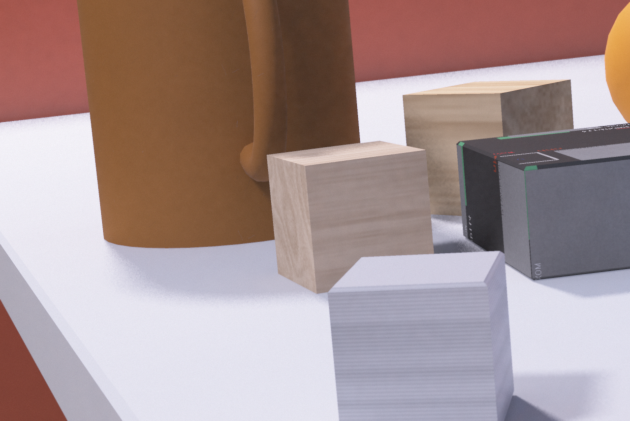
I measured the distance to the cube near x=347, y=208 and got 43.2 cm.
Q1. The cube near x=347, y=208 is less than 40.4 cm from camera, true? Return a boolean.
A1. False

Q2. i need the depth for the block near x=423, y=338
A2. 28.4 cm

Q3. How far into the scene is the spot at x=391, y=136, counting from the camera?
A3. 82.8 cm

